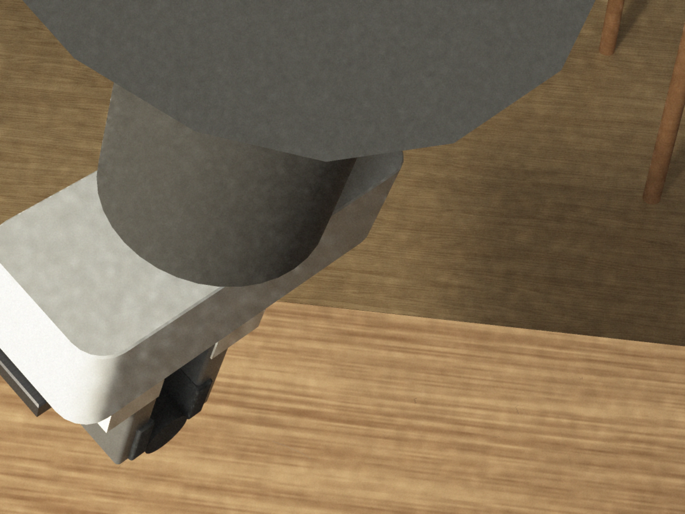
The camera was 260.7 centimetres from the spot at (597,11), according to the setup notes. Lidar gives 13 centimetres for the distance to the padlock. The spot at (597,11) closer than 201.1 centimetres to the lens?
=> nope
